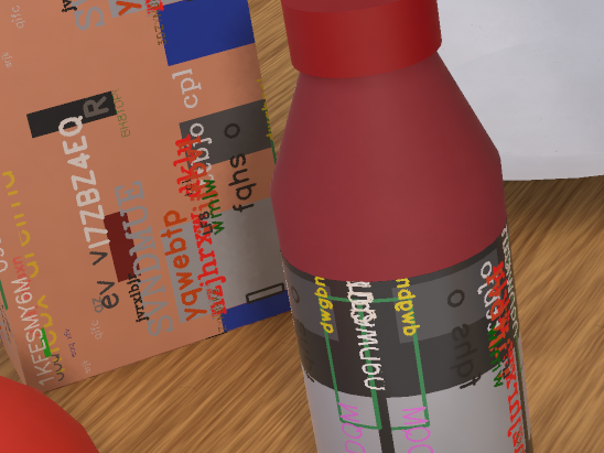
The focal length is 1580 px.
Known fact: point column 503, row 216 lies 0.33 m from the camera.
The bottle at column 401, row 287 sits 0.32 m from the camera.
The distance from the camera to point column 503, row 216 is 0.33 m.
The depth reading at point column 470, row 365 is 0.33 m.
